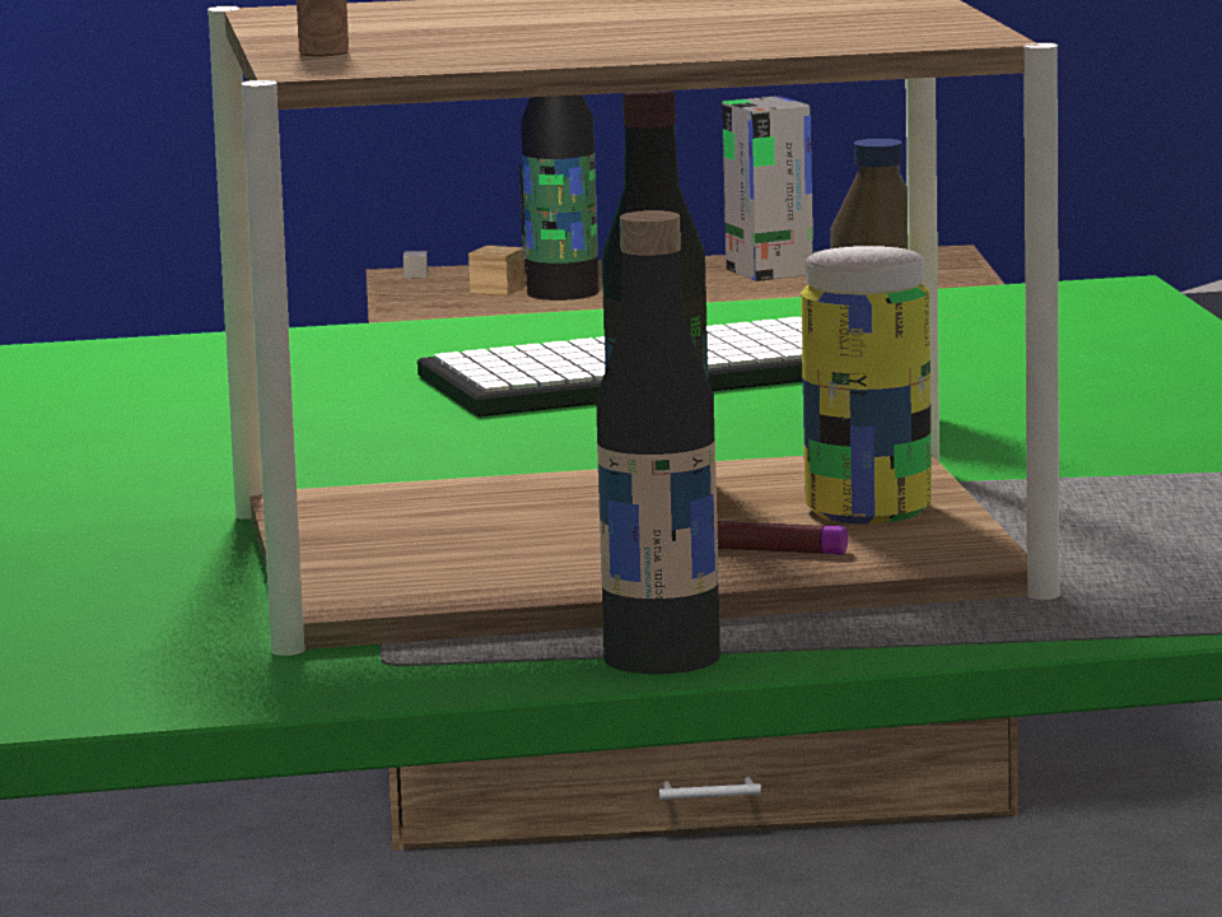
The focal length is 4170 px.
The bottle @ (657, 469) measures 6 cm across.
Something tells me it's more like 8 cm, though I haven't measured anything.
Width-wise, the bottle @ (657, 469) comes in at 6 cm.
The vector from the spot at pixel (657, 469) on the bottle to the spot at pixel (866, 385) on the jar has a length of 26 cm.
